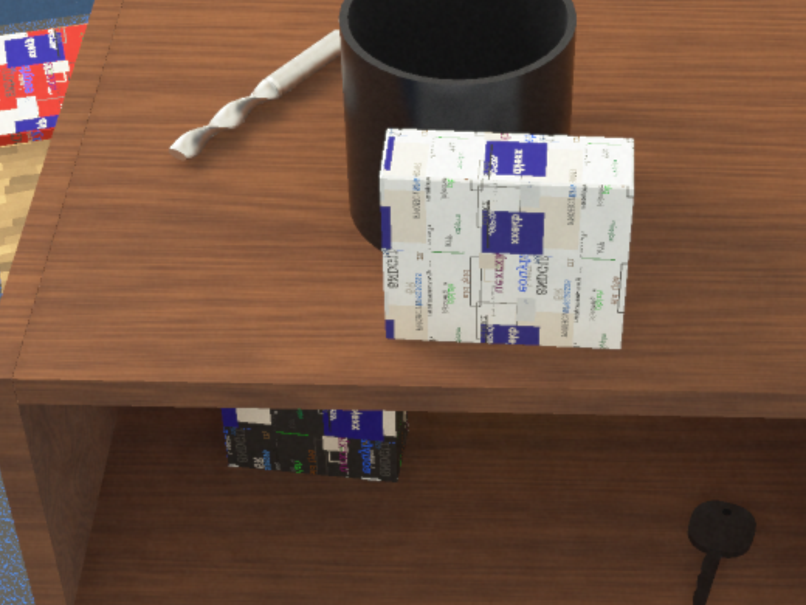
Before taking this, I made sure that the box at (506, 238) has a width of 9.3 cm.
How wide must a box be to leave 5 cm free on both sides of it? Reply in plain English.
It works out to 19.3 cm.
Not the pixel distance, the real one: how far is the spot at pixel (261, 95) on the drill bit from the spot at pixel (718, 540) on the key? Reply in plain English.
29.5 cm
